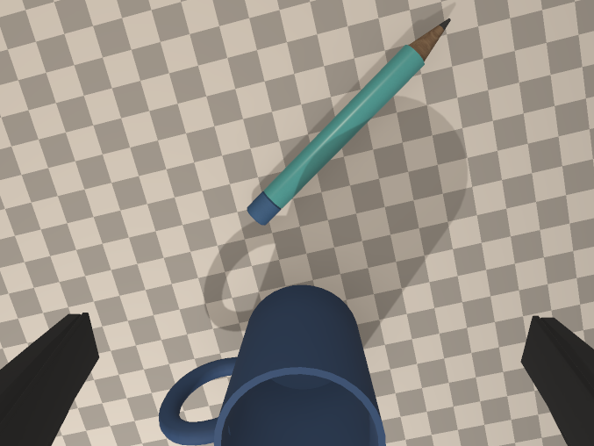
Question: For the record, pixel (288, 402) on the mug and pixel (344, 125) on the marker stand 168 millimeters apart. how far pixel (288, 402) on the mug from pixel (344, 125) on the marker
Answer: 168 millimeters

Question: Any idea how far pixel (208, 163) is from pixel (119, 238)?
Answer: ~73 millimeters

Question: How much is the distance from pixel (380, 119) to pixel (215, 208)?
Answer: ~111 millimeters

